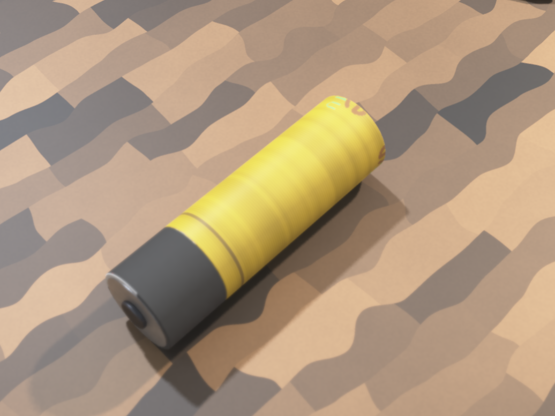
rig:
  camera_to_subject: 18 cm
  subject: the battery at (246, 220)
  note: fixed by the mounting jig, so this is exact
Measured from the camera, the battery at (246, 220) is 18 cm away.
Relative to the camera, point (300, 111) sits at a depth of 22 cm.
